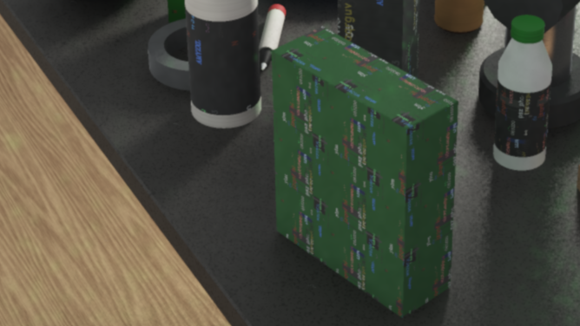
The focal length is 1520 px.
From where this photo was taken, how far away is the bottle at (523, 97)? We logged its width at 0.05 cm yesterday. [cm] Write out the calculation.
0.05 cm can't be right, so I'll go by the picture.
Physical size: about 4.9 cm
Edges: (496, 90), (550, 94)
Apparent size = sqrt((550 - 496)^2 + (94 - 90)^2) = 54 px
Depth = focal length * physical size / apparent size = 1520 * 4.9 / 54 = 137.9 cm
